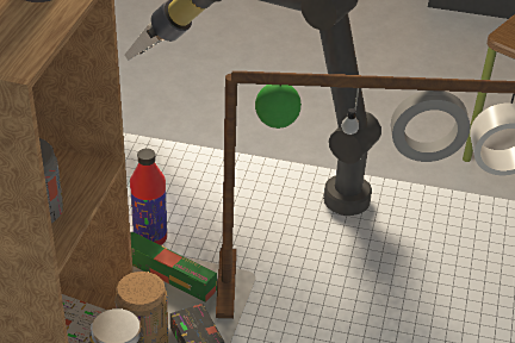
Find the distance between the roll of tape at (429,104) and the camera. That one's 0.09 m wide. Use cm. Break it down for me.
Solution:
True size ≈ 9.0 cm (as stated)
Opposite edges: (391, 126), (469, 126)
Size in the image = 469 − 391 = 78 px
Focal length ≈ 1020 px
Depth = focal length × true size ÷ size in the image = 1020 × 9.0 ÷ 78 = 117.7 cm
